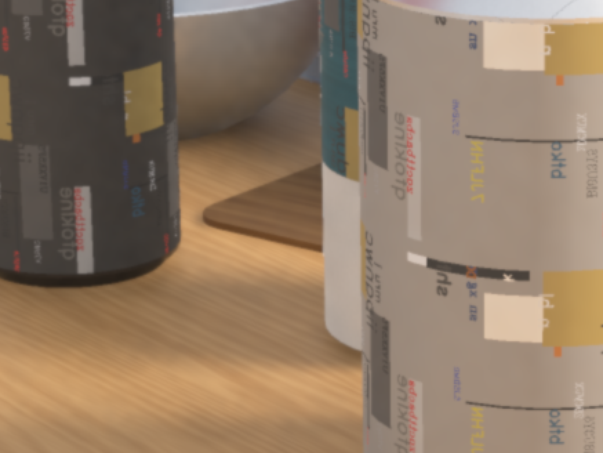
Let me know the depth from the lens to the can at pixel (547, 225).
Around 56.1 centimetres.
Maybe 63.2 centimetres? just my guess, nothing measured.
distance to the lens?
Around 56.1 centimetres.
